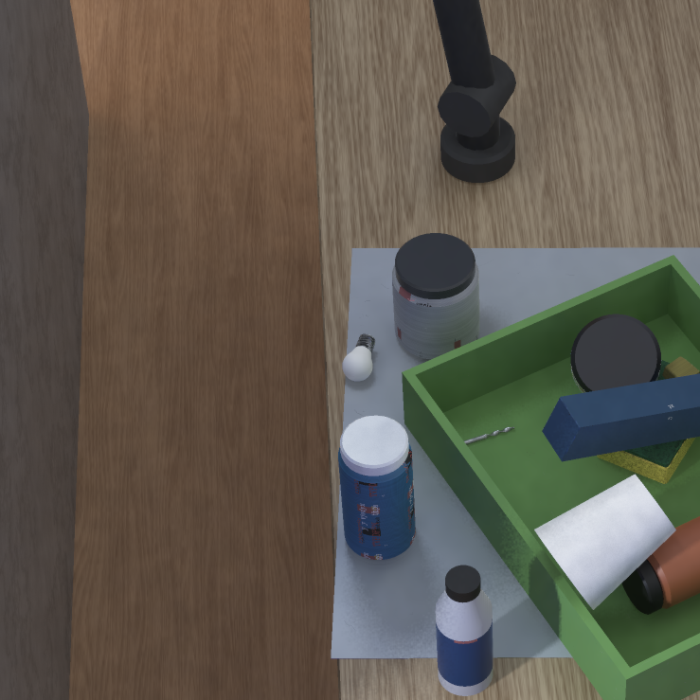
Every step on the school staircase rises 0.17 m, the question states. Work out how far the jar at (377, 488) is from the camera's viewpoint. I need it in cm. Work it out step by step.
Real size ≈ 6.4 cm
Edges: (341, 490), (413, 485)
Size in the image = √((413 − 341)² + (490 − 485)²) = 72 px
Focal length ≈ 2720 px
Depth = focal length × real size ÷ size in the image = 2720 × 6.4 ÷ 72 = 241.8 cm
